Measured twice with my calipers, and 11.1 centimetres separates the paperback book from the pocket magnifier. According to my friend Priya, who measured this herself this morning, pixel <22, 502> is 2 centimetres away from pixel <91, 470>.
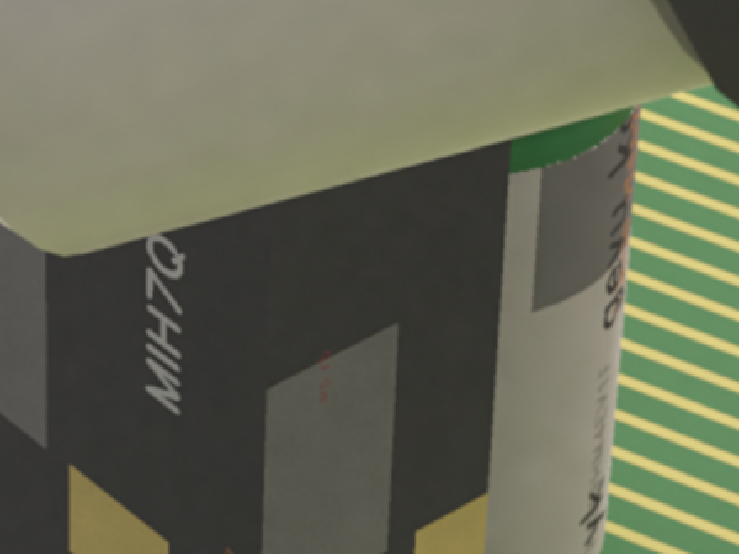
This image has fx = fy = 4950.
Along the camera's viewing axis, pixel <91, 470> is 61.4 centimetres out.
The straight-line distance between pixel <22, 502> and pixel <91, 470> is 2 centimetres.
